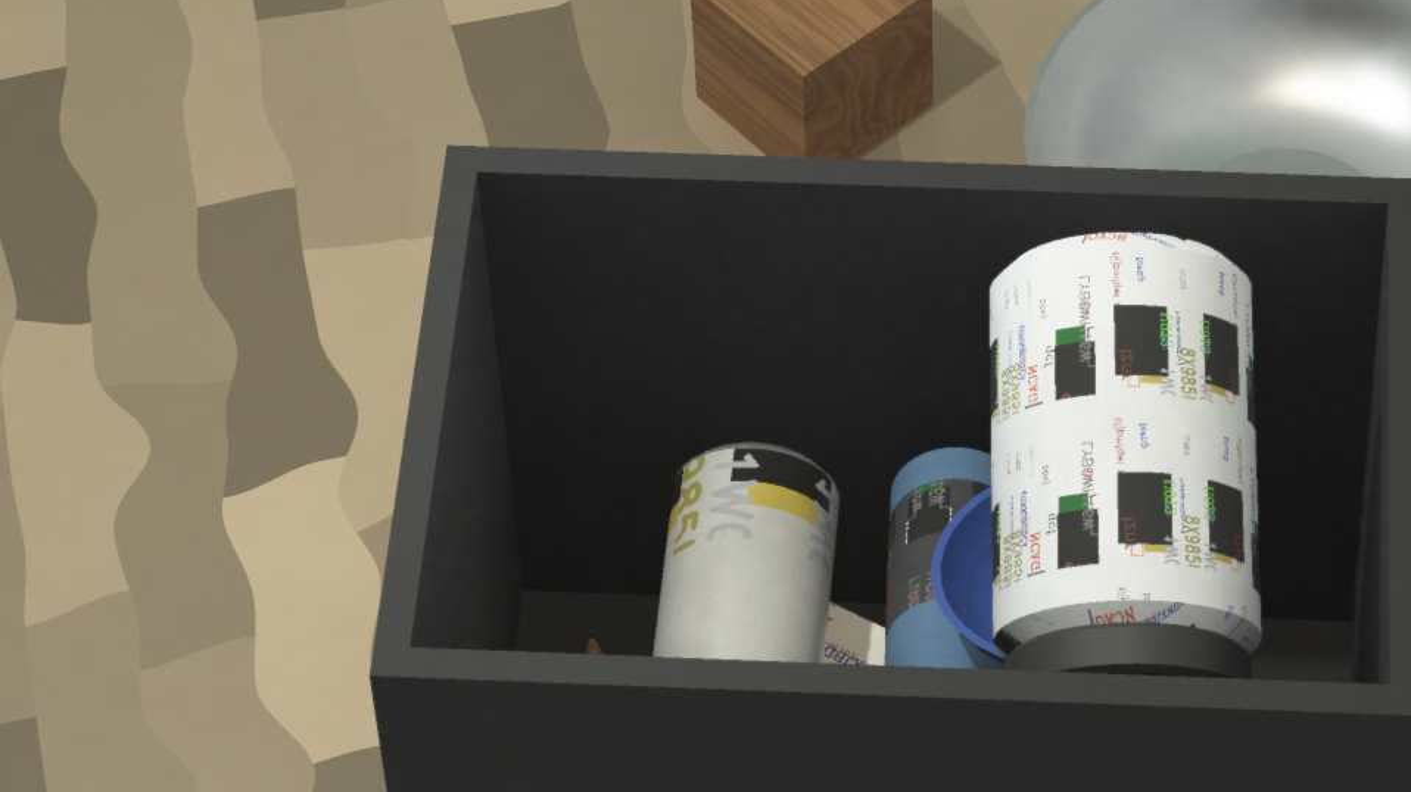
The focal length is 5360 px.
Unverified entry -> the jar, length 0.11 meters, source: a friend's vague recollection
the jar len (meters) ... 0.13
